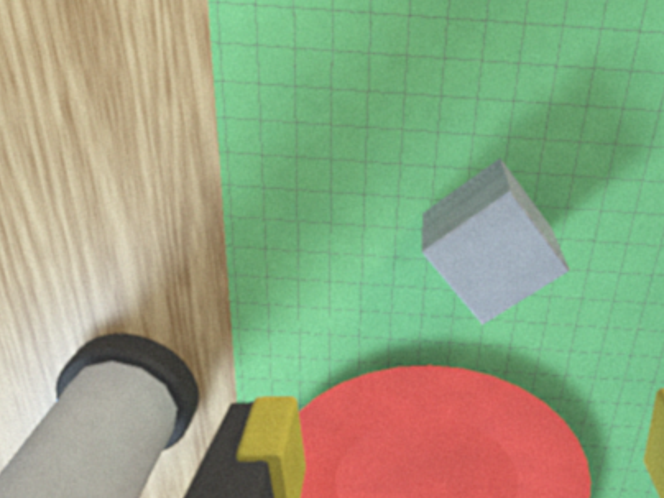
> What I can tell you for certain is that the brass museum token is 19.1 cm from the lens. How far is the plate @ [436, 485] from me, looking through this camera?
46.3 cm
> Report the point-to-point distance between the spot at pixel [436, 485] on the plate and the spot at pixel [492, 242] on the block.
22.5 cm
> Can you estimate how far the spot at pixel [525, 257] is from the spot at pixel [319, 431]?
20.1 cm
